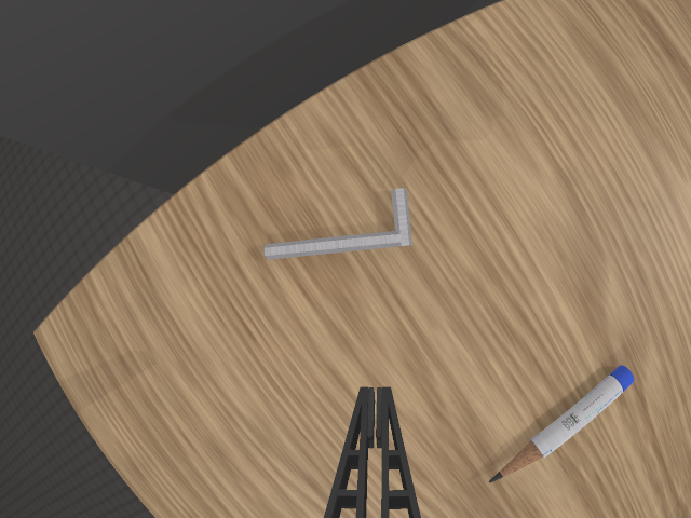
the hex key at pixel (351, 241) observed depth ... 8.2 inches
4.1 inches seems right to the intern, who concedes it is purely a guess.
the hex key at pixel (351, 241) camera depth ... 8.2 inches
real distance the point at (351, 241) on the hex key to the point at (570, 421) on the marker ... 7.1 inches
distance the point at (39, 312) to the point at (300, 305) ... 61.4 inches
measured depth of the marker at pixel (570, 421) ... 7.7 inches
